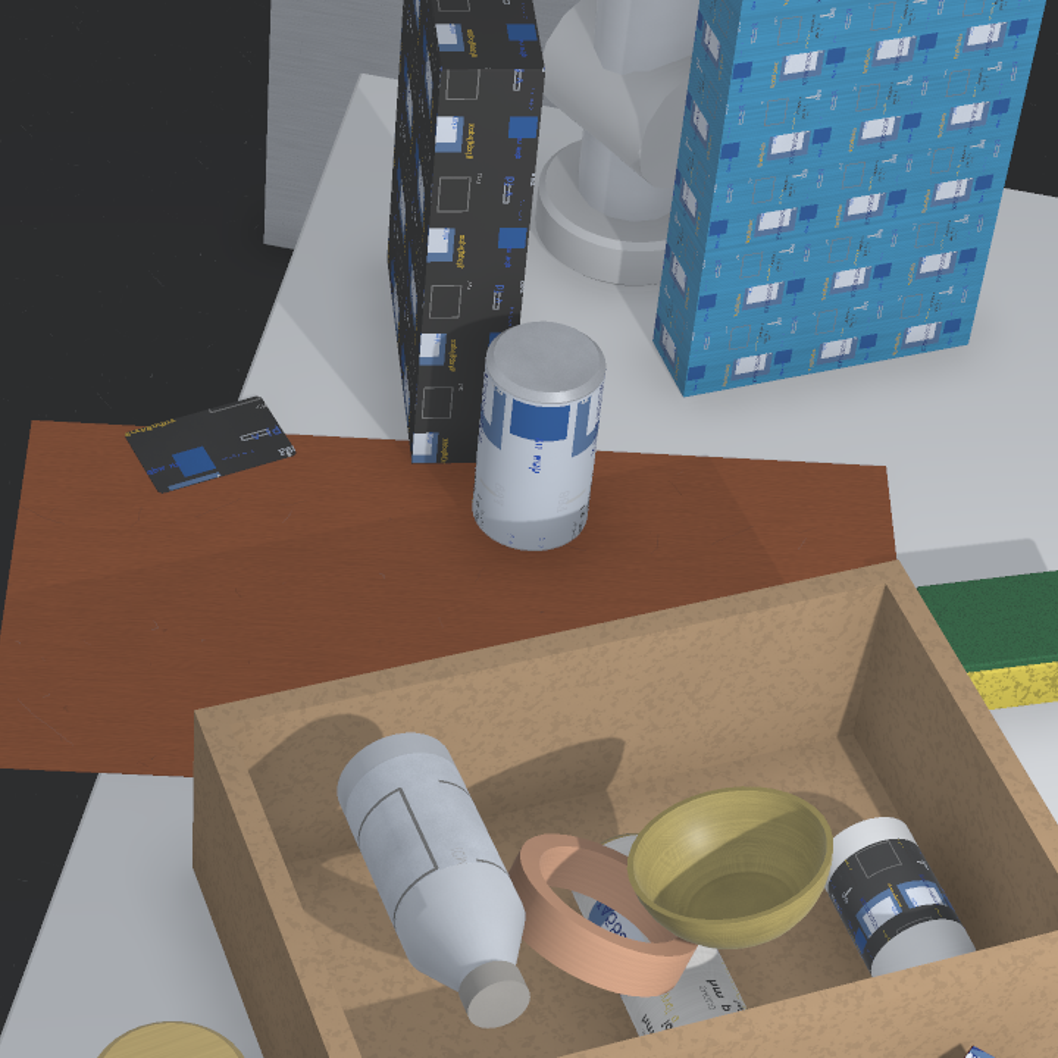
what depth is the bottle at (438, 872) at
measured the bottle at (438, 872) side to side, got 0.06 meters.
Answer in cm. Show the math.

True size ≈ 6.0 cm (your figure)
Edge pixels: (387, 907), (499, 855)
Size in the image = √((499 − 387)² + (907 − 855)²) = 123 px
Focal length ≈ 3390 px
Depth = focal length × true size ÷ size in the image = 3390 × 6.0 ÷ 123 = 165.4 cm
